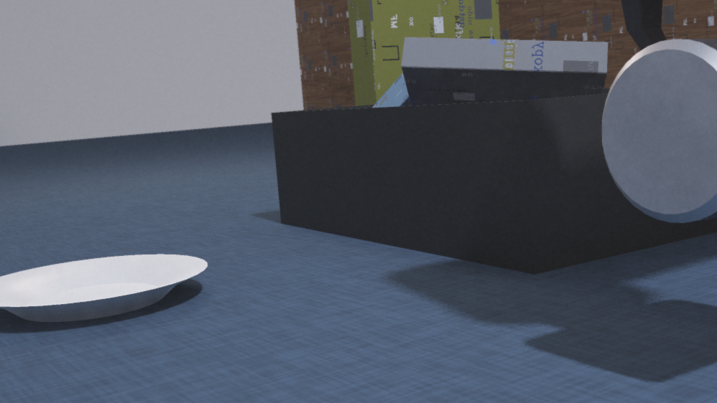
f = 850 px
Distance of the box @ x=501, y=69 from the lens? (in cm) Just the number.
74.1

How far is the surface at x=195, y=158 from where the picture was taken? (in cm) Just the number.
225.6

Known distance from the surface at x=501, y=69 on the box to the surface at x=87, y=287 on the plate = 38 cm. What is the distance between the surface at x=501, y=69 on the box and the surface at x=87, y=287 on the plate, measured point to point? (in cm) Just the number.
38

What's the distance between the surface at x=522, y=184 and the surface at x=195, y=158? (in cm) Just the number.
173.8

